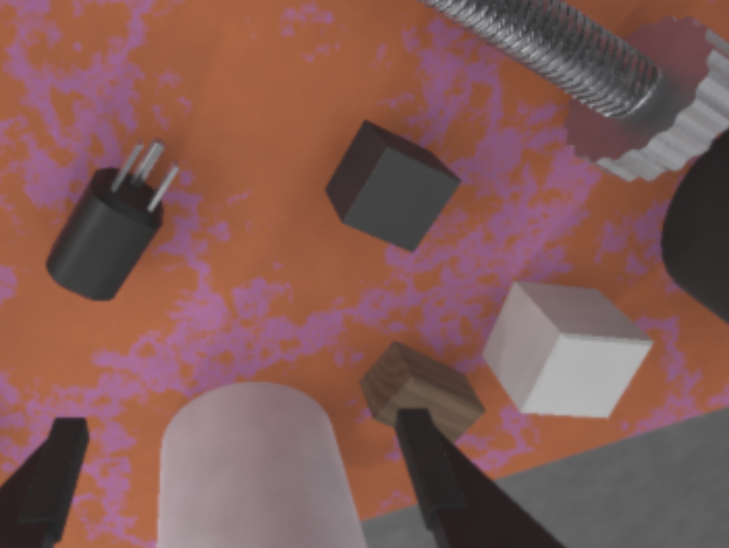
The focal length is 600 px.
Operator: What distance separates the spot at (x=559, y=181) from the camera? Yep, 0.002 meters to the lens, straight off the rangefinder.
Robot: It looks closer to 0.243 meters, so I'd double-check that 0.002 meters.
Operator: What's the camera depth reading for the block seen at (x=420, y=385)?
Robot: 0.245 meters
